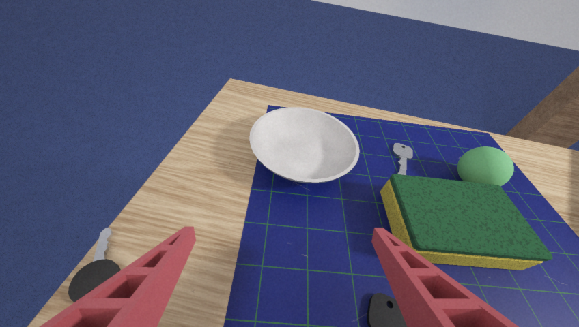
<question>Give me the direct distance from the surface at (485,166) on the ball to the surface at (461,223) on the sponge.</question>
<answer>The distance is about 73 mm.</answer>
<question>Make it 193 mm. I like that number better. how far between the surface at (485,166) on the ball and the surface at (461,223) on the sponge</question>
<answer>It comes to 73 mm.</answer>
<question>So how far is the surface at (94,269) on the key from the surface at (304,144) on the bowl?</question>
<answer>Around 180 mm, point to point.</answer>
